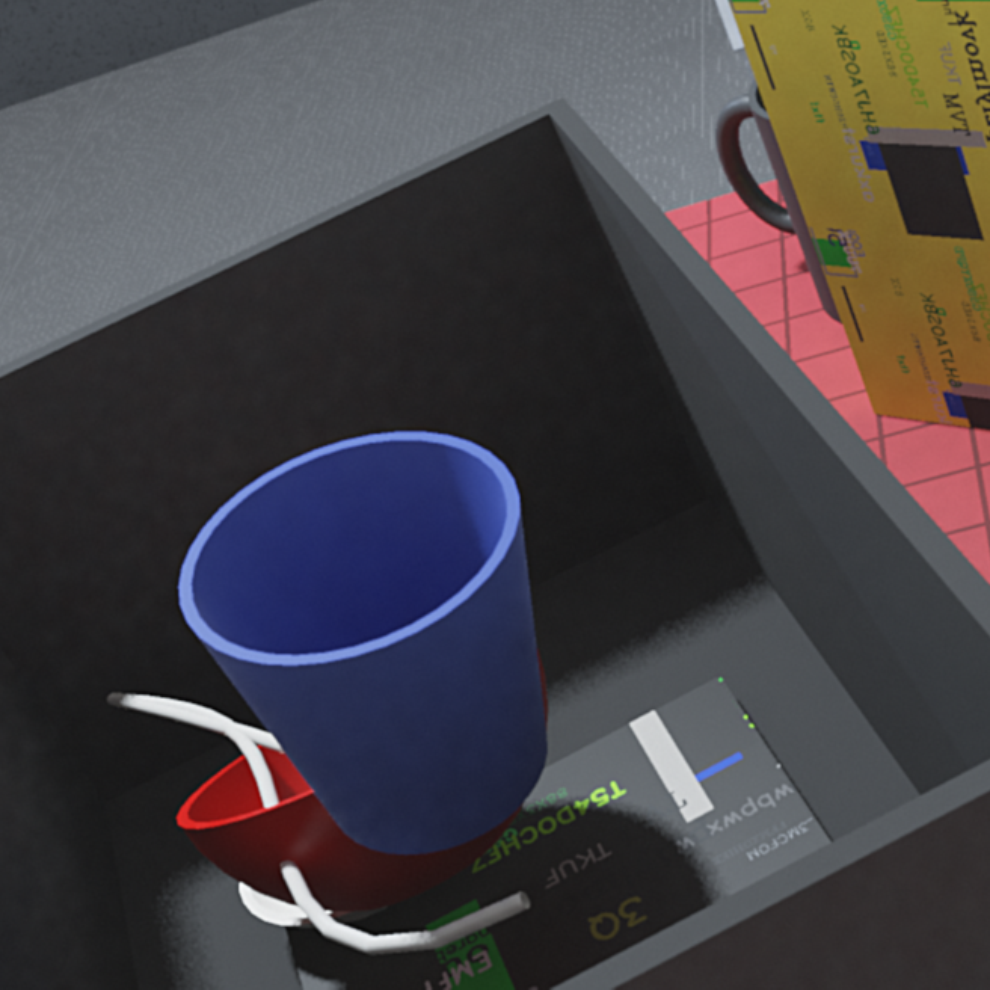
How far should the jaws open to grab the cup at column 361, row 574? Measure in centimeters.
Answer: 7.5 cm
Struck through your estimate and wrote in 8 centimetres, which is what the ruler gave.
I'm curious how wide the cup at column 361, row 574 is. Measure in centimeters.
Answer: 8 cm
